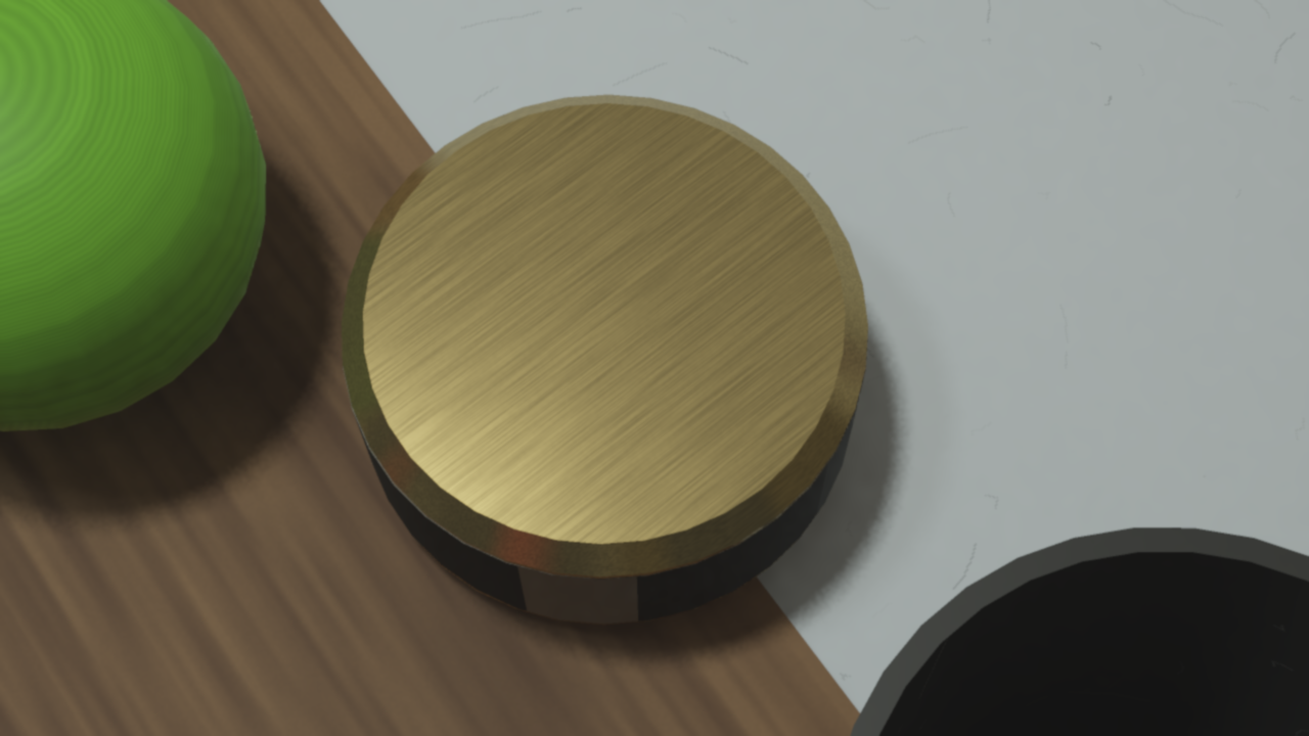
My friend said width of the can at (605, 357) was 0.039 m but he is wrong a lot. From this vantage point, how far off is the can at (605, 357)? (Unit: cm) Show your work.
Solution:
Actual span ≈ 8.4 cm
Opposite edges: (347, 294), (853, 421)
Span in the image = √((853 - 347)² + (421 - 294)²) = 522 px
Focal length ≈ 2090 px
Distance = focal length × actual span / span in the image = 2090 × 8.4 / 522 = 33.6 cm
